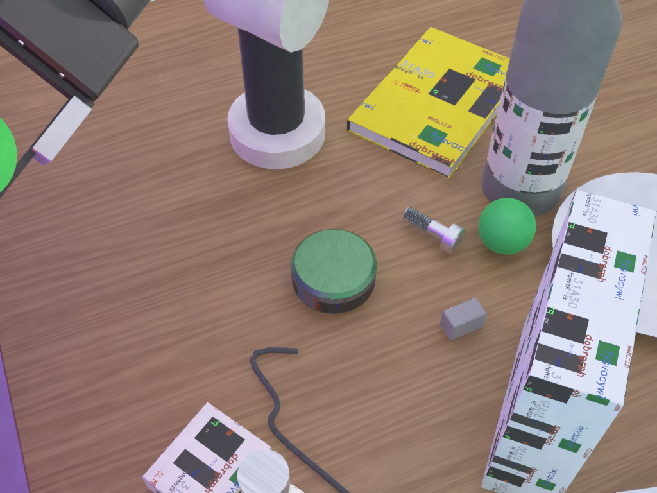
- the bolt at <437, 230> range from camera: 83.6 cm
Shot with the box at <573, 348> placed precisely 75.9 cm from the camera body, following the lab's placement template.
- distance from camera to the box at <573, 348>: 75.9 cm
